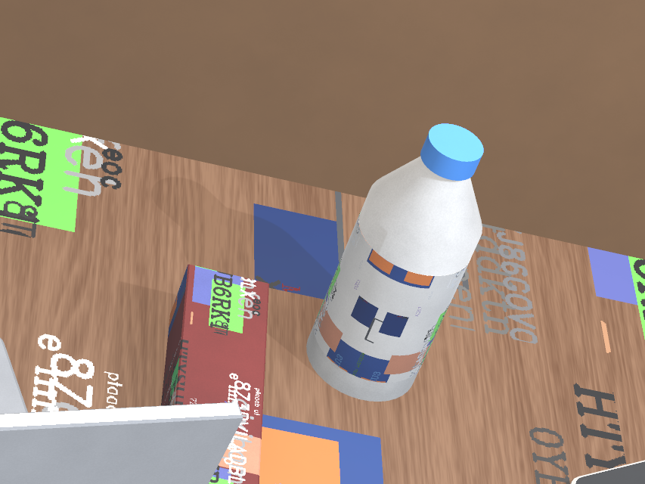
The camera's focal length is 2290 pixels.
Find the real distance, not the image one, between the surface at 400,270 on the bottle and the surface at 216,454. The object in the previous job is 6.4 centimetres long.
28 centimetres.

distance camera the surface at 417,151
142.9 centimetres.

